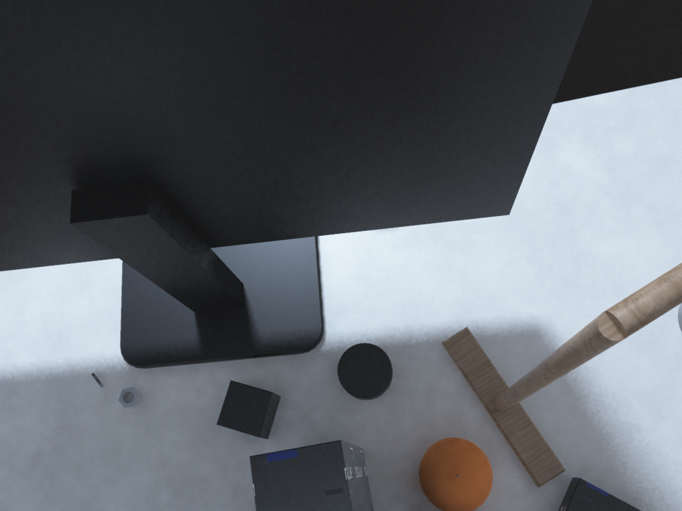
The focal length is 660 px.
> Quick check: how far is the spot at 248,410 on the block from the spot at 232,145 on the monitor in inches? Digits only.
12.1
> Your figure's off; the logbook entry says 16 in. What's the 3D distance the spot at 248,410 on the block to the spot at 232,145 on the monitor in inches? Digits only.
16
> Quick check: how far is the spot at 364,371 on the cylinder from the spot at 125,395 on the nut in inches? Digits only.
13.2
